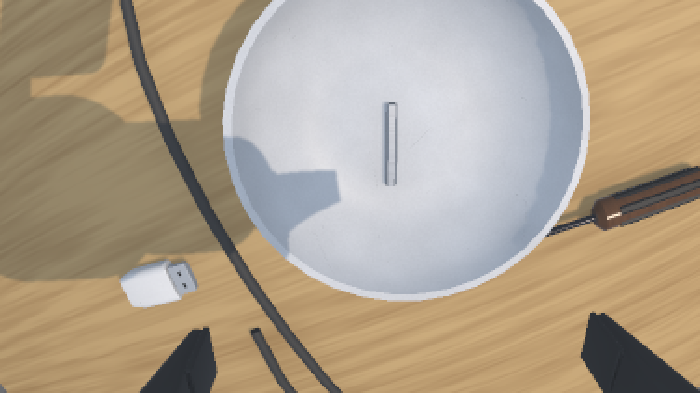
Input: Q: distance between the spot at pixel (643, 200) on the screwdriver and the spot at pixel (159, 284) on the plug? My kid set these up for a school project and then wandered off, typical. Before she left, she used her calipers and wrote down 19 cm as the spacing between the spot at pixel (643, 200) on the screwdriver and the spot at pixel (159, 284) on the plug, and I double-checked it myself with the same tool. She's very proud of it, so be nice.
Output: 19 cm
